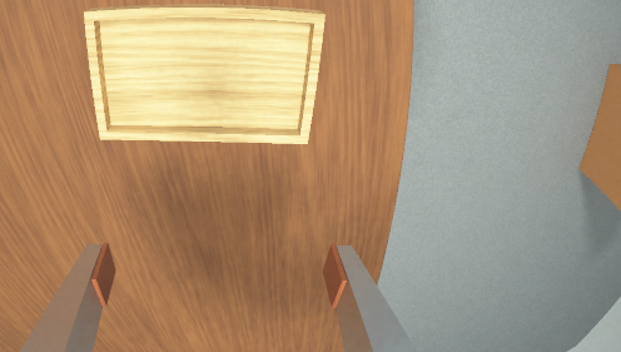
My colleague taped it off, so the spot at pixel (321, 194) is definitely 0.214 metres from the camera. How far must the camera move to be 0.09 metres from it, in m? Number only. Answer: 0.124
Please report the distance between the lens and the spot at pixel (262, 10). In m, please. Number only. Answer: 0.136
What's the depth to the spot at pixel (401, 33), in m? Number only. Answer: 0.165
